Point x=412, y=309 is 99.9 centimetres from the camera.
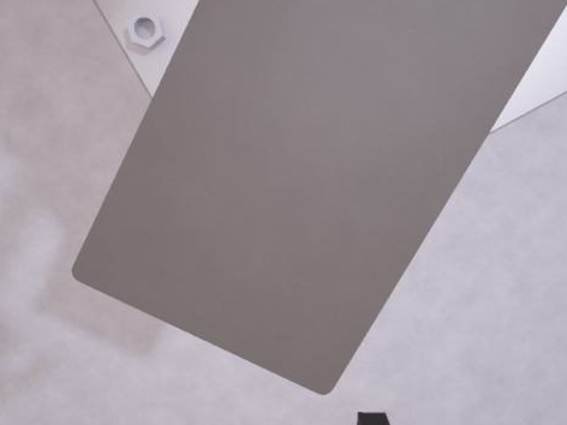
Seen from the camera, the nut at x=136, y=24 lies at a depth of 23.9 centimetres.
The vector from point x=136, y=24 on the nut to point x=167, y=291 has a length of 15.3 centimetres.
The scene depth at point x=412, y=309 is 99.9 centimetres.
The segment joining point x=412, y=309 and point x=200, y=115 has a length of 86.1 centimetres.
